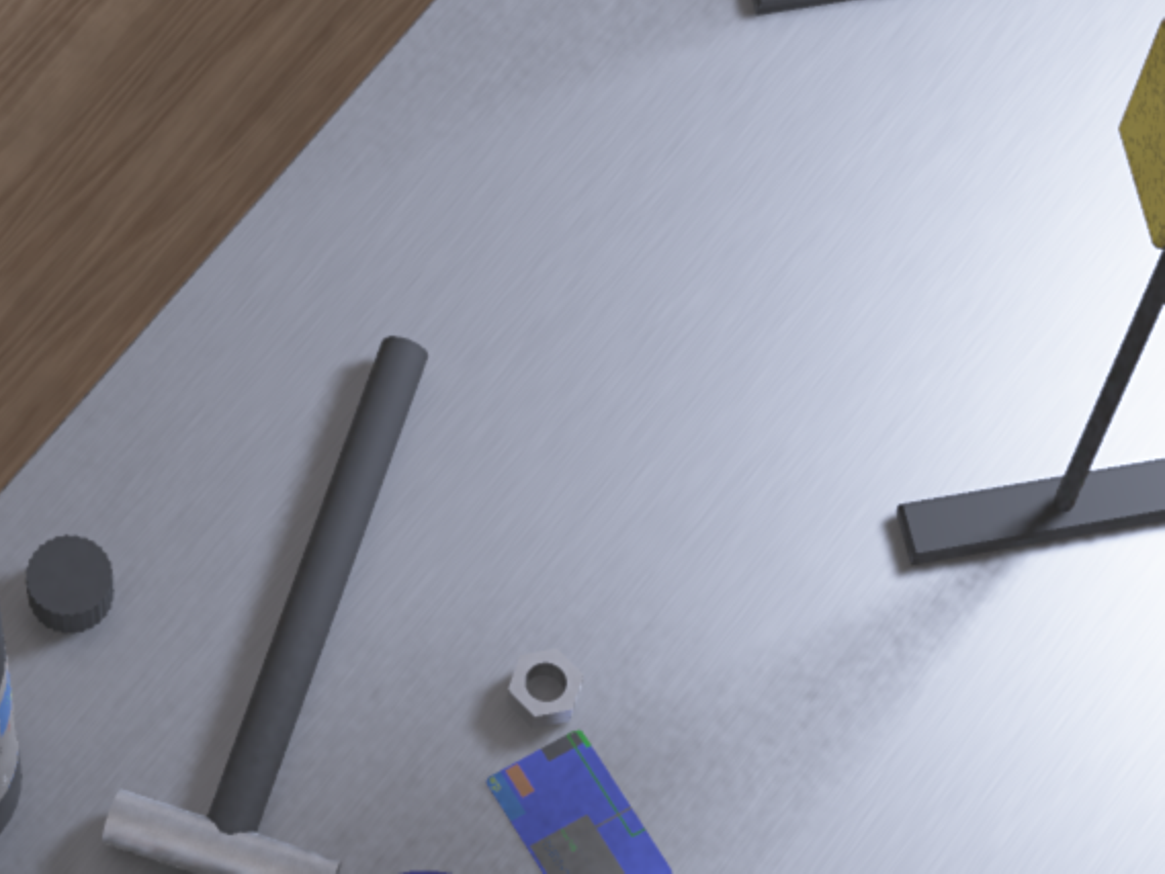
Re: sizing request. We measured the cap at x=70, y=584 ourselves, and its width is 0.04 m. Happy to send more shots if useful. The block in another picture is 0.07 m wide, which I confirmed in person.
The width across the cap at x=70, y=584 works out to 0.04 m.
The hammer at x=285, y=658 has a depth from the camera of 1.91 m.
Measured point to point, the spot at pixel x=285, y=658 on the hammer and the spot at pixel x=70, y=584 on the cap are 0.11 m apart.
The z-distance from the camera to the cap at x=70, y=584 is 1.93 m.
